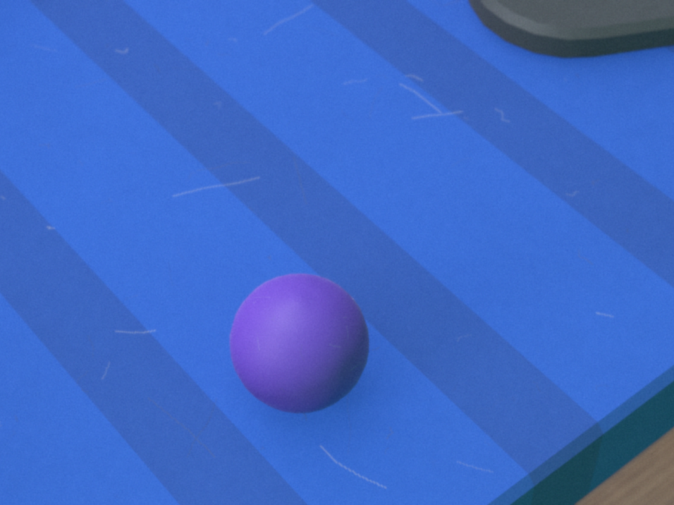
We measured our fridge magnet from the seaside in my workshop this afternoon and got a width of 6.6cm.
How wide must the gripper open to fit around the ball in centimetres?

2.7 cm

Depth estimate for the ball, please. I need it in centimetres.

27 cm

